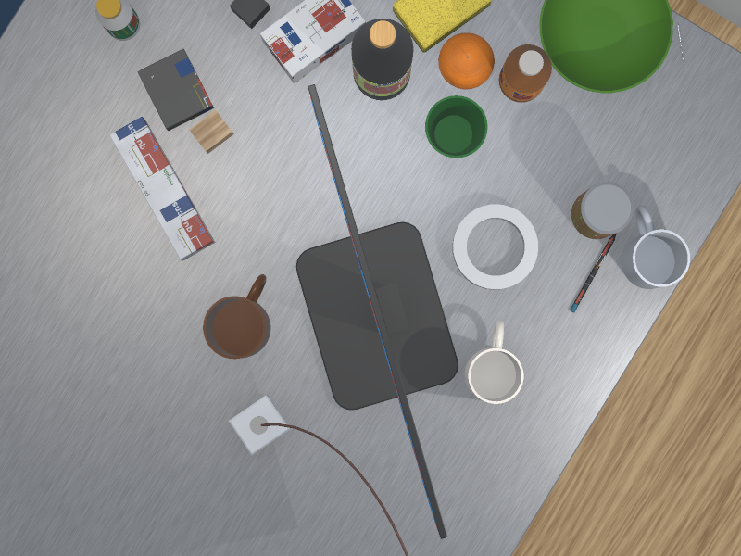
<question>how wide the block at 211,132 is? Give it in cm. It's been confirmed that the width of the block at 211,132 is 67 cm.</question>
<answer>That 67 cm doesn't fit this picture. I'd estimate 4 cm.</answer>
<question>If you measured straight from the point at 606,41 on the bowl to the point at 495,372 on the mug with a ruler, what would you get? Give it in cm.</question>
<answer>46 cm</answer>
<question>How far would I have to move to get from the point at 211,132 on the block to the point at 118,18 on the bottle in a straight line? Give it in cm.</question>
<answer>19 cm</answer>
